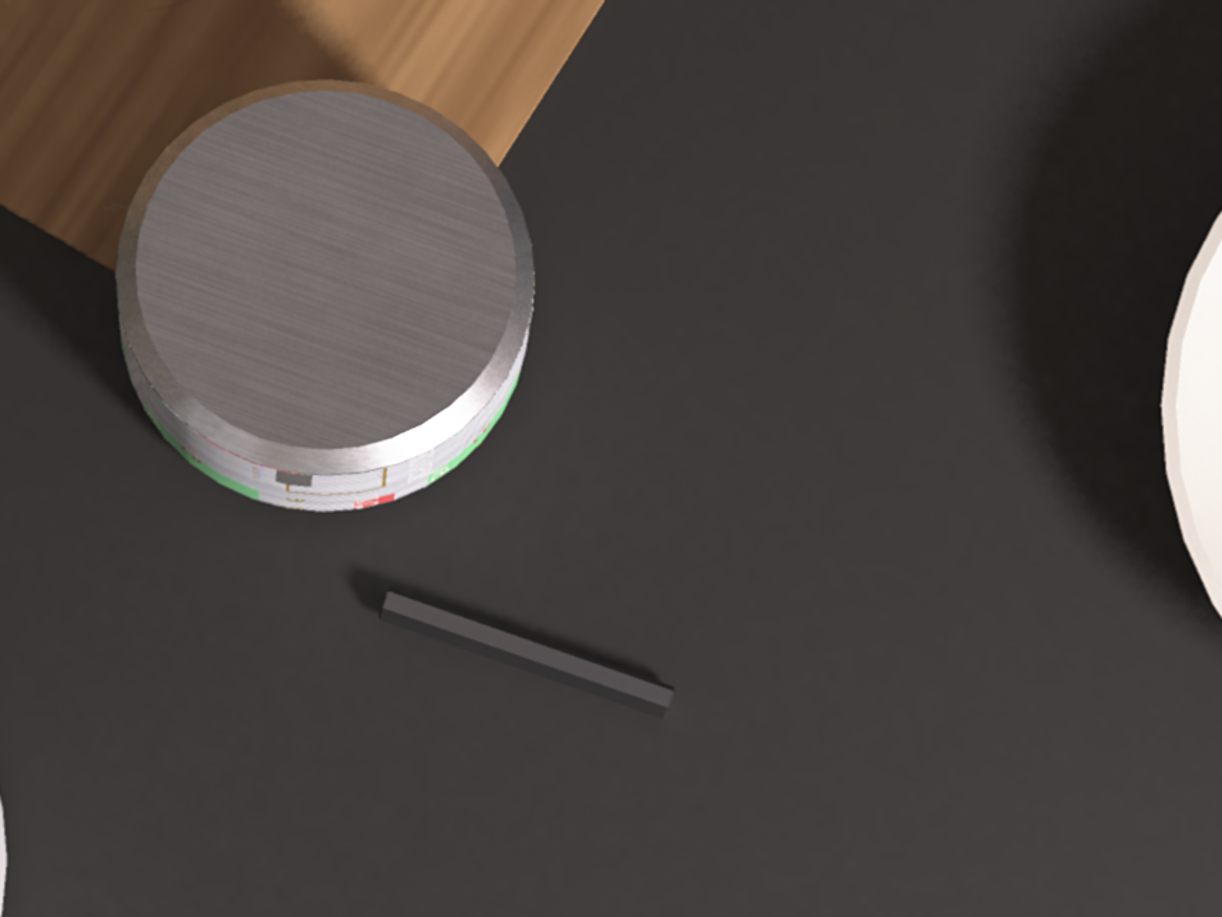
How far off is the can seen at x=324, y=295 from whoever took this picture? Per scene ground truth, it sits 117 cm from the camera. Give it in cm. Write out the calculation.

Distance: about 117.0 cm (given)
There's nothing to calculate: the depth is 117.0 cm.
